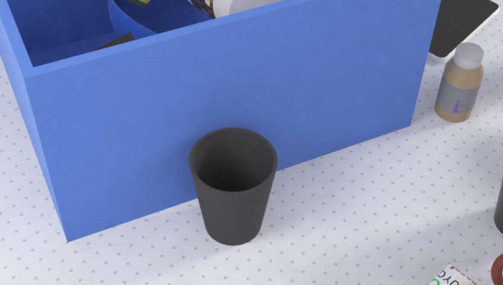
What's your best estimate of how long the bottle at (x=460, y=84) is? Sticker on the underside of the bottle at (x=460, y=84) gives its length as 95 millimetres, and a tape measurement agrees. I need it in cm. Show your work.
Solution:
Physical span = 9.5 cm (as stated)
Answer: 9.5 cm
